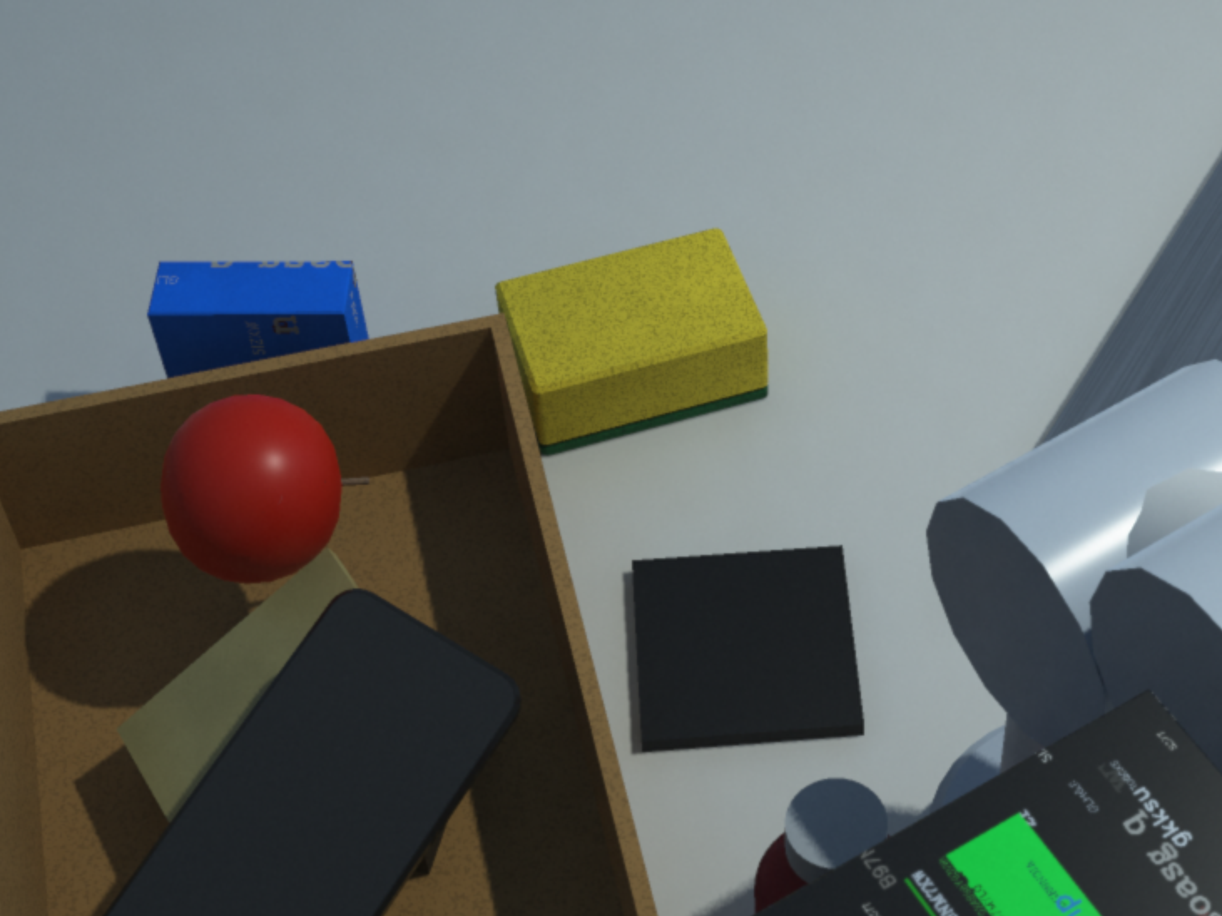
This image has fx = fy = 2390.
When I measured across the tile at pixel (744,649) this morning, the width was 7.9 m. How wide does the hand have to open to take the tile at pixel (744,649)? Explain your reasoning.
7.9 m can't be right, so I'll go by the picture.
Depth ≈ 87.6 cm
Edge pixels: (638, 656), (853, 639)
Size in pixels = √((853 − 638)² + (656 − 639)²) = 216 px
Physical size = depth × size in pixels / focal length = 87.6 × 216 / 2390 = 7.9 cm
